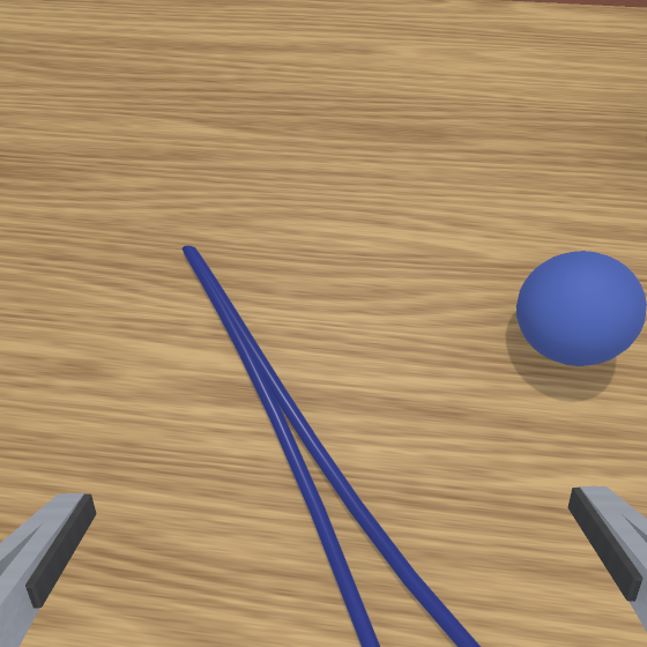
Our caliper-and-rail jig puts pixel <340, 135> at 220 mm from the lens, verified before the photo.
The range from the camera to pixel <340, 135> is 220 mm.
